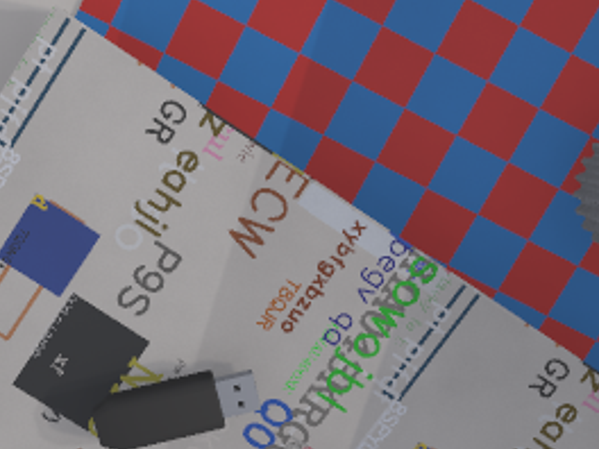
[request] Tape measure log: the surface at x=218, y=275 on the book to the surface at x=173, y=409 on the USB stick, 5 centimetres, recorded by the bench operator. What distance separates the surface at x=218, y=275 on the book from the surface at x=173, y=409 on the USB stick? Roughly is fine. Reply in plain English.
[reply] From what you told me, 5 centimetres.
